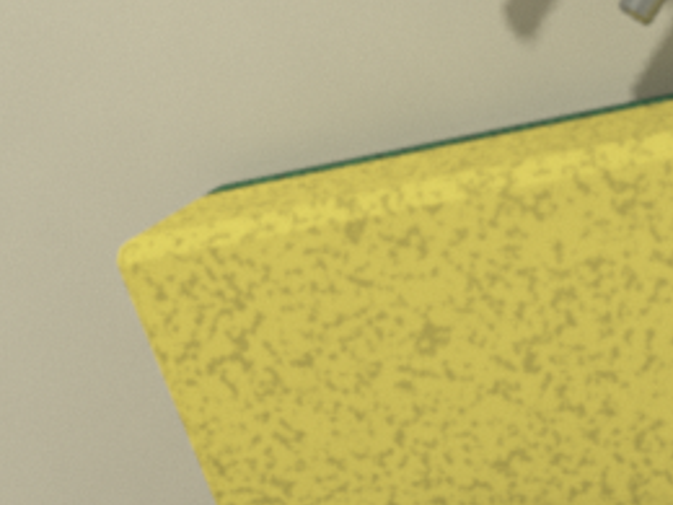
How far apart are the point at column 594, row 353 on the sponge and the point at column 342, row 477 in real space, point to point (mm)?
Around 32 mm.

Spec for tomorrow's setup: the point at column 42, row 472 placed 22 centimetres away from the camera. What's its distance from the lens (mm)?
Around 132 mm.

